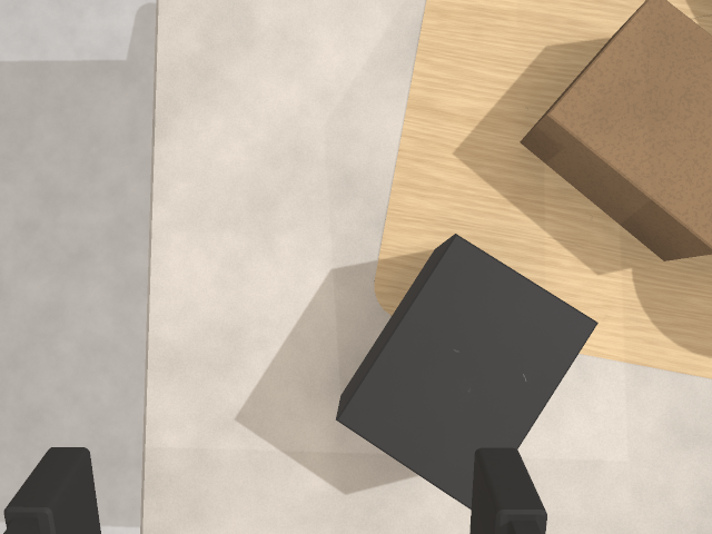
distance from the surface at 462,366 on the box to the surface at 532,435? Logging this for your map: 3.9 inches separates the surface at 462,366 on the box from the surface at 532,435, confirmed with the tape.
3.9 inches
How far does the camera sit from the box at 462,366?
10.7 inches
